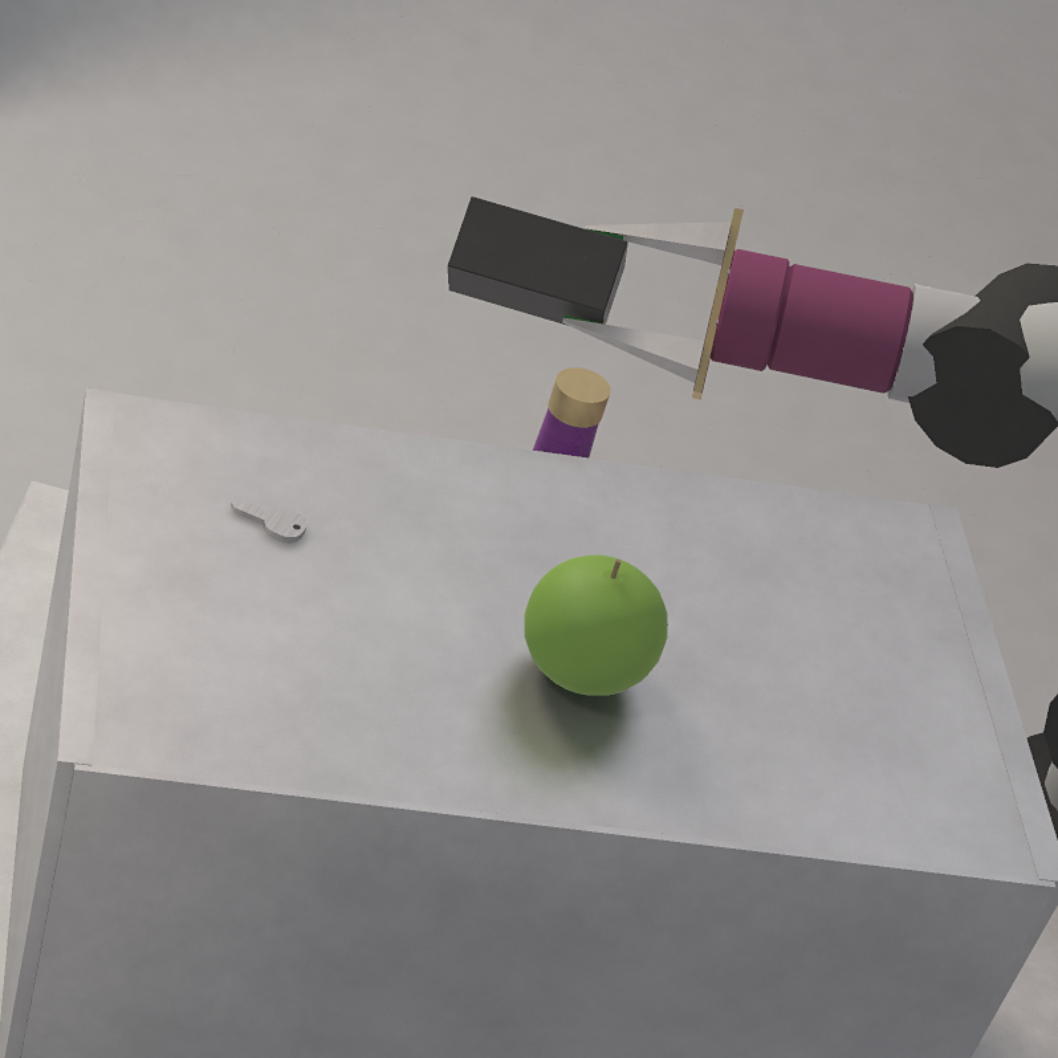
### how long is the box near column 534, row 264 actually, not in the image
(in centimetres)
11

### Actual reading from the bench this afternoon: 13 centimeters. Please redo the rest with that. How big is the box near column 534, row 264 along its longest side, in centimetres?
13

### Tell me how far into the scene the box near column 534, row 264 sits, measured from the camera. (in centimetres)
207

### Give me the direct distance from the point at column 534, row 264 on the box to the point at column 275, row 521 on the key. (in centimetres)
55

